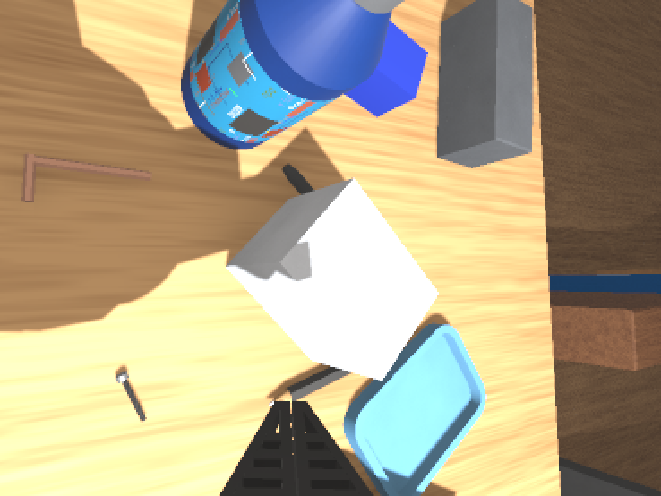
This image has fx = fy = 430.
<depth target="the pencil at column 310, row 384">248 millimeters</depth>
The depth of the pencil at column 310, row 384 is 248 millimeters.
